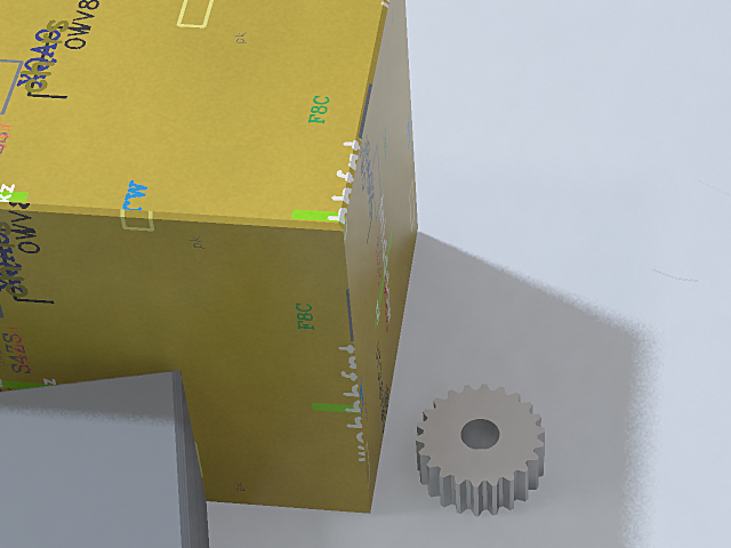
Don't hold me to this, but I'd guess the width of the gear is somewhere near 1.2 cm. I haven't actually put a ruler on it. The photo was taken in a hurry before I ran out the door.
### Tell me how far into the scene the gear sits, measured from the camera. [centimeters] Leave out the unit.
35.3

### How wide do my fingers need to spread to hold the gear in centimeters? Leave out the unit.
2.2

